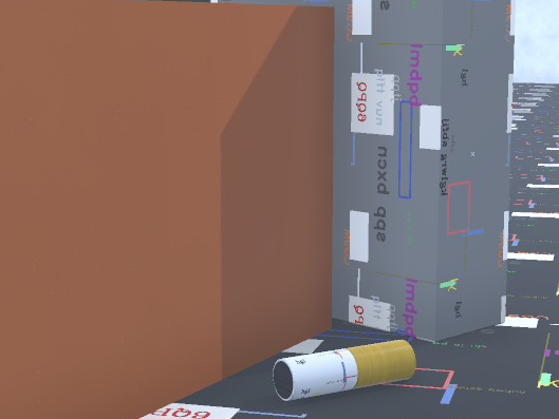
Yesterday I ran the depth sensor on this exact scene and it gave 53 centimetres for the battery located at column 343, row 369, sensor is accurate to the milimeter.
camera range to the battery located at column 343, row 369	53 centimetres
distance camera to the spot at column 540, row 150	159.5 centimetres
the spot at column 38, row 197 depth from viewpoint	43.7 centimetres
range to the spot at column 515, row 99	270.3 centimetres
